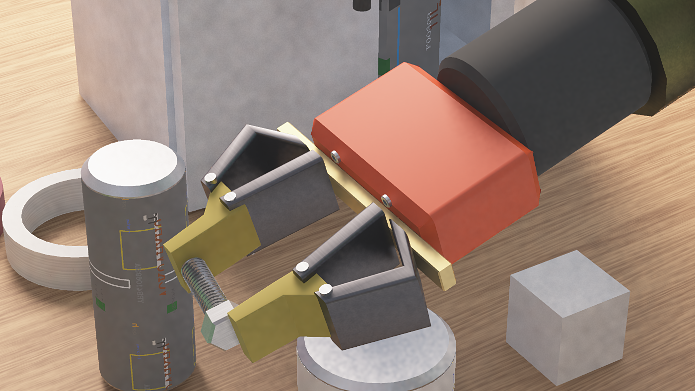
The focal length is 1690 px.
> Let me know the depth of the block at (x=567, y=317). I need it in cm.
89.5
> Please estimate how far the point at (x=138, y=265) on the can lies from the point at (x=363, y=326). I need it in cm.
29.4
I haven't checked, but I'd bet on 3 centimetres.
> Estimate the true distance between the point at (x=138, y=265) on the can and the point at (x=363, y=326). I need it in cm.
29.4
